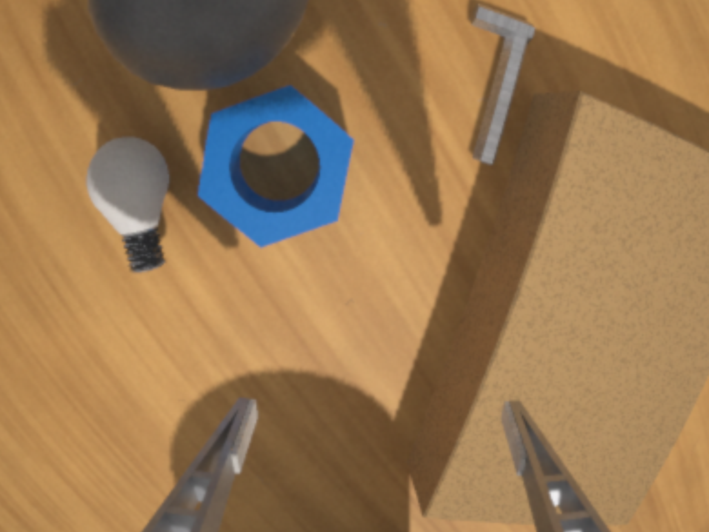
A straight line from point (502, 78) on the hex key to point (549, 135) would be 24 millimetres long.
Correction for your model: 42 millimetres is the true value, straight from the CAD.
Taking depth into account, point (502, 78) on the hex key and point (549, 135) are 42 millimetres apart.
